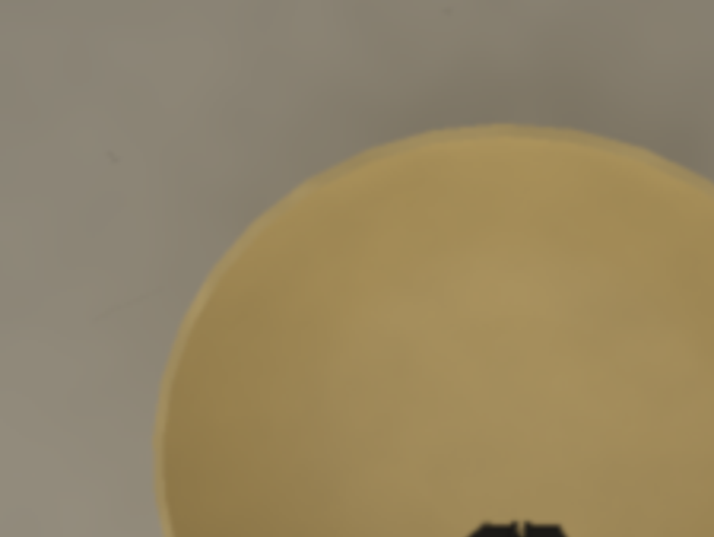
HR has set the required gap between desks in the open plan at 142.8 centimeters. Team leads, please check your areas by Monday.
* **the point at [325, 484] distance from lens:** 29.8 centimeters
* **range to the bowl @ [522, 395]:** 29 centimeters
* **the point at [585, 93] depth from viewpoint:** 27.7 centimeters
